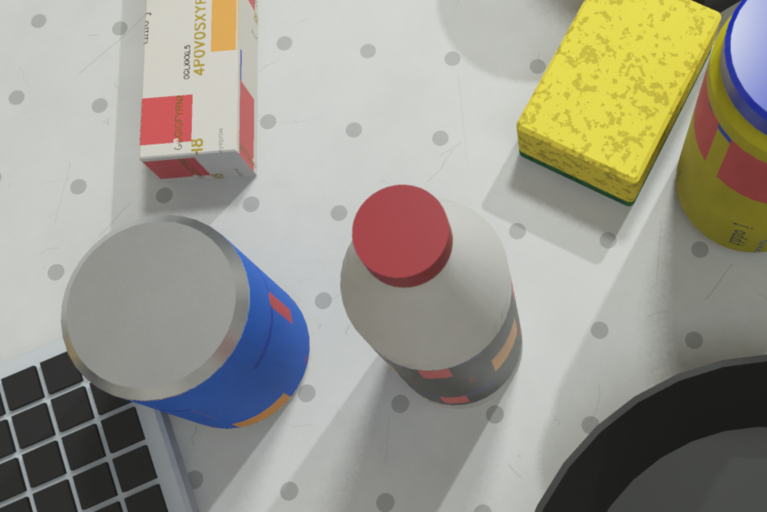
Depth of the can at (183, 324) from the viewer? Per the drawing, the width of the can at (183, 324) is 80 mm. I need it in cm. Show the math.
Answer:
Actual size = 8.0 cm (your figure)
Edge pixels: (159, 409), (217, 231)
Apparent size = sqrt((217 - 159)**2 + (409 - 231)**2) = 187 px
Focal length ~ 1030 px
Distance from the camera = focal length * actual size / apparent size = 1030 * 8.0 / 187 = 44.1 cm
